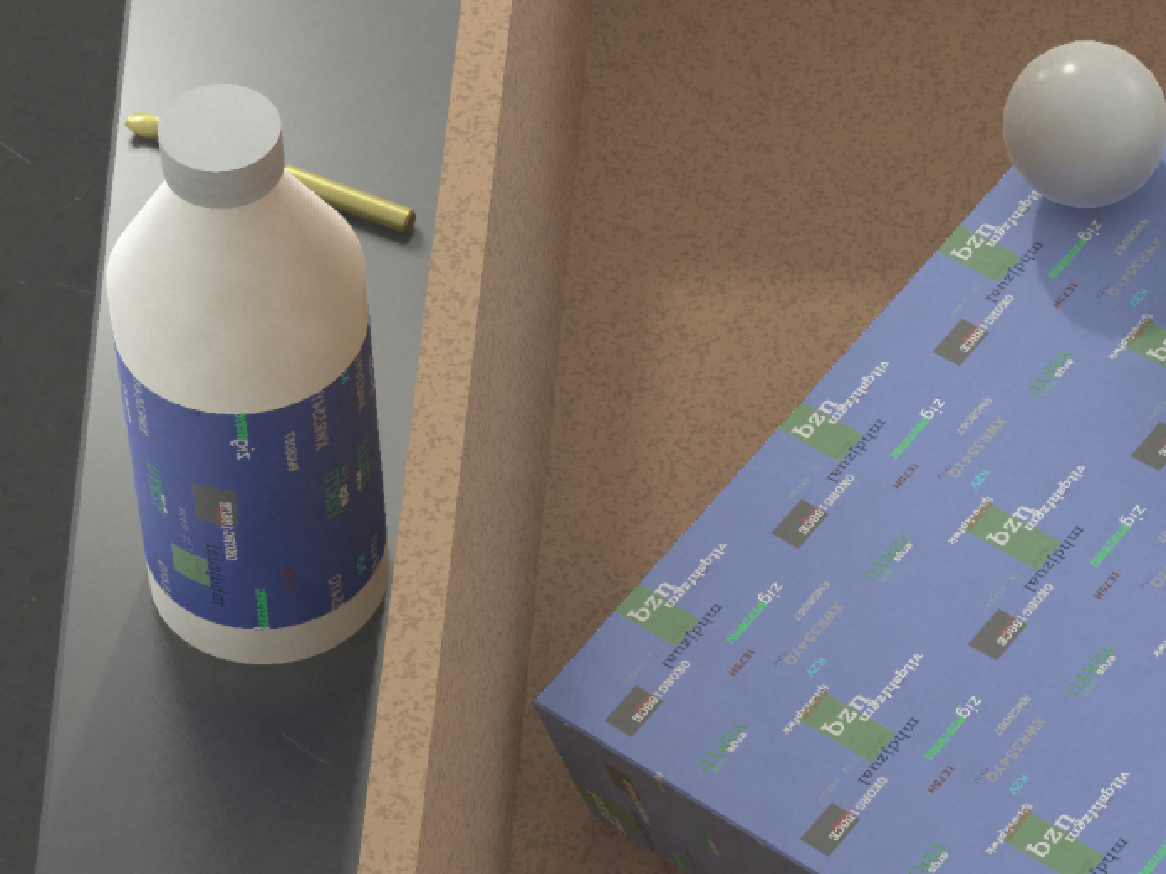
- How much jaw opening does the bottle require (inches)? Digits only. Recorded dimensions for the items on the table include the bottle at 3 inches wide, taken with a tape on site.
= 3
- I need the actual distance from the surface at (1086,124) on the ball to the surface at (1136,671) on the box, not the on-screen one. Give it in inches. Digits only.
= 7
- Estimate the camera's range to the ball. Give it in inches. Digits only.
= 56.1
